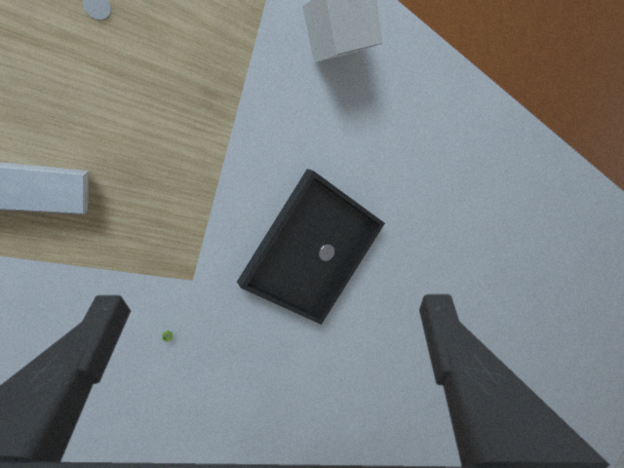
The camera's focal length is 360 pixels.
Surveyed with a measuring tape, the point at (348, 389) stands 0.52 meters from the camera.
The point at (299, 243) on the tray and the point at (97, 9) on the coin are 0.28 meters apart.
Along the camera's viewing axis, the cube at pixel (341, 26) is 0.32 meters out.
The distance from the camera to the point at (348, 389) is 0.52 meters.
